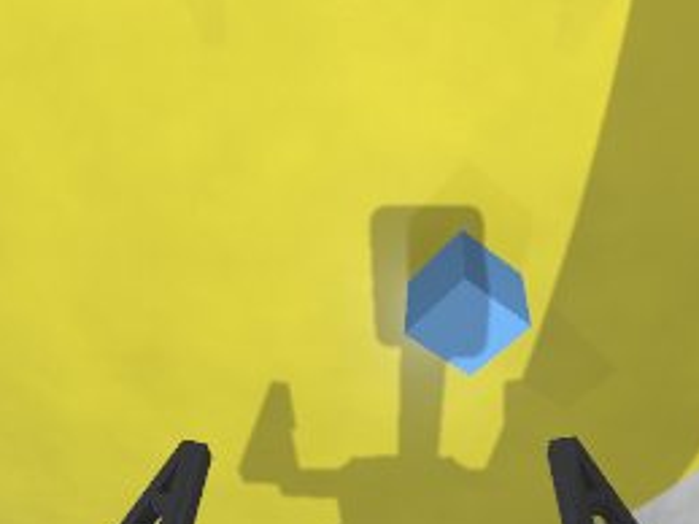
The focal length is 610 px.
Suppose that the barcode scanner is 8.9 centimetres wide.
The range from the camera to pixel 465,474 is 24.5 centimetres.
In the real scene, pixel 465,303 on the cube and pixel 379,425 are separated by 9 centimetres, point to point.
